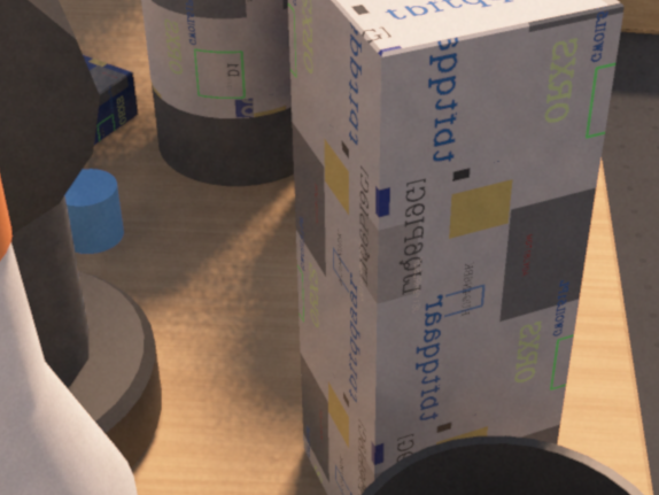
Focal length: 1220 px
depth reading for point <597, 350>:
513 mm.
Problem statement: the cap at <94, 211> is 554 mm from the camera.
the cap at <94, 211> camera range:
554 mm.
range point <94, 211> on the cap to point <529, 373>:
244 mm.
